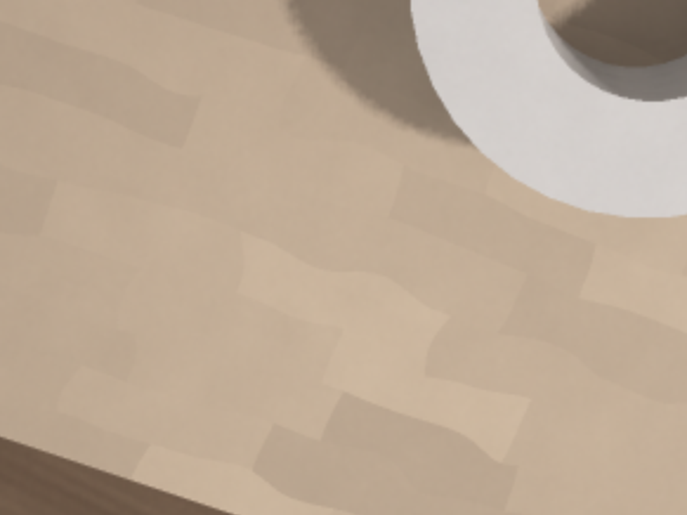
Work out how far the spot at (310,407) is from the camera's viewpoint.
0.226 m.
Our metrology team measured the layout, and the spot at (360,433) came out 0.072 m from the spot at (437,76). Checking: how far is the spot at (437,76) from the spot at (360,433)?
0.072 m.
